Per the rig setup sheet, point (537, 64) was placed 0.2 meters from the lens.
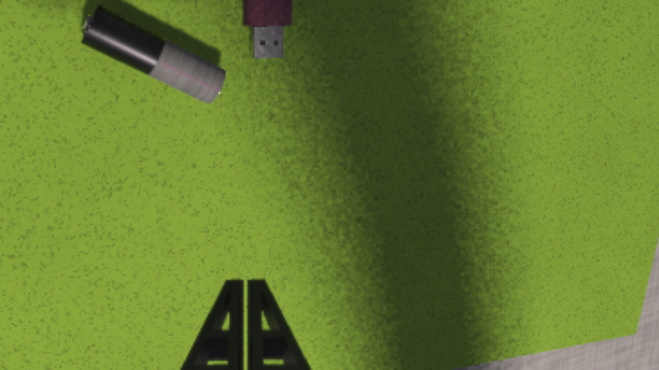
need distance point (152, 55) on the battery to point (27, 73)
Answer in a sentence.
I get 0.033 meters.
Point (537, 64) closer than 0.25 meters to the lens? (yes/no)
Yes
